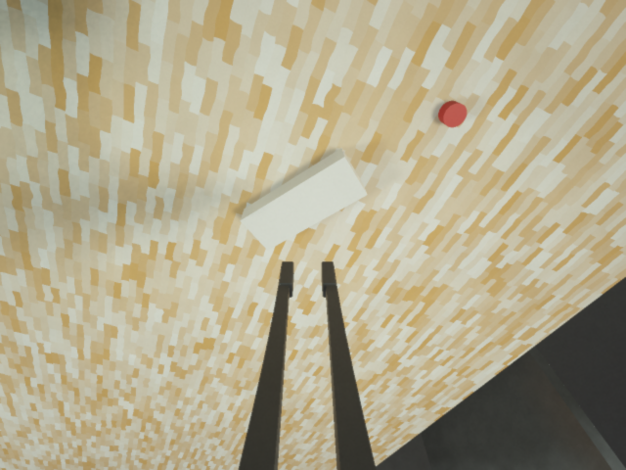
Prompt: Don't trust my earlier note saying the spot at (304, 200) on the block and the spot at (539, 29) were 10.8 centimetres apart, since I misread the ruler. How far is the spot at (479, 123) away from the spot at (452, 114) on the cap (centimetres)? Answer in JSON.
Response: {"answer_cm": 3.5}

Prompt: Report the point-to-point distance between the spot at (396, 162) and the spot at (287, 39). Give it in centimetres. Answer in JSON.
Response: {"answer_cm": 13.3}

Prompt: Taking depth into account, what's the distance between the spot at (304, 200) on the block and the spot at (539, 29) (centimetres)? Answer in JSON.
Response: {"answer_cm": 21.5}

